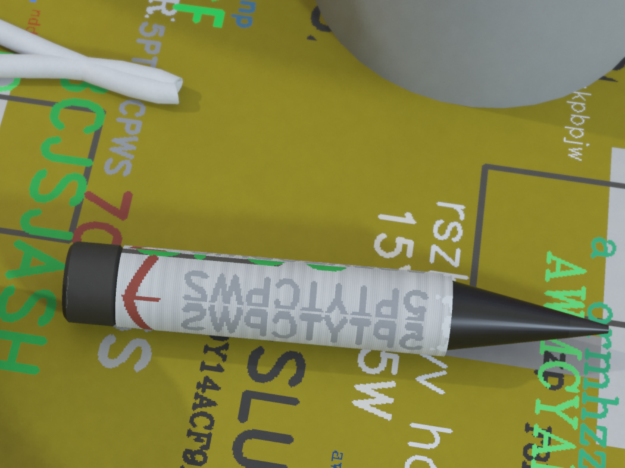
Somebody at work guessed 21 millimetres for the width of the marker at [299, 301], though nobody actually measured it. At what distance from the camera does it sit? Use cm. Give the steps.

Actual size ≈ 1.7 cm
Edges: (332, 345), (339, 264)
Apparent size = √((339 − 332)² + (345 − 264)²) = 81 px
Focal length ≈ 1570 px
Depth = focal length × actual size / apparent size = 1570 × 1.7 / 81 = 33.0 cm
